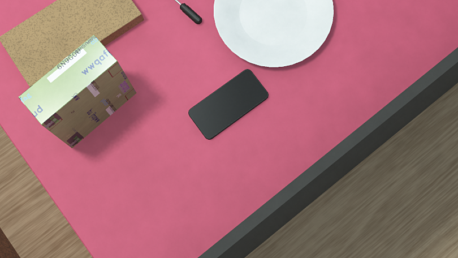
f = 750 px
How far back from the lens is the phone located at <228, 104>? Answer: around 146 centimetres
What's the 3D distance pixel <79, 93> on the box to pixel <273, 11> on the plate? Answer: around 46 centimetres
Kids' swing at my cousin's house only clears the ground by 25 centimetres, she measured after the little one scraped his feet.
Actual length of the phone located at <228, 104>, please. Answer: around 15 centimetres
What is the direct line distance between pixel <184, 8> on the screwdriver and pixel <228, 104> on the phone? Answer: around 22 centimetres
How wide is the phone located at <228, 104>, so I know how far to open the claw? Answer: around 7 centimetres
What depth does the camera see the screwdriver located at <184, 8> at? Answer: around 152 centimetres
